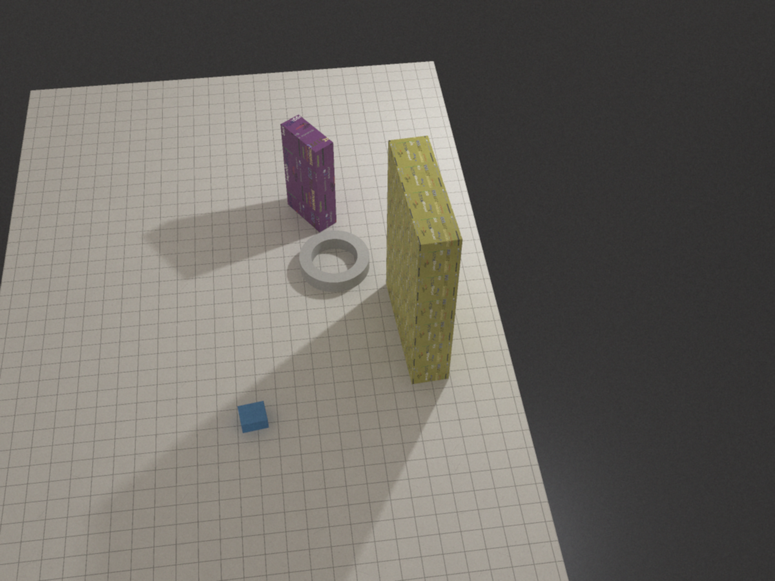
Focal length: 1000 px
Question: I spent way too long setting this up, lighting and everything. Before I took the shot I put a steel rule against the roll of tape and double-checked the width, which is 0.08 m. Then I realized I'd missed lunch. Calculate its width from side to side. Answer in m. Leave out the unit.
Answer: 0.08

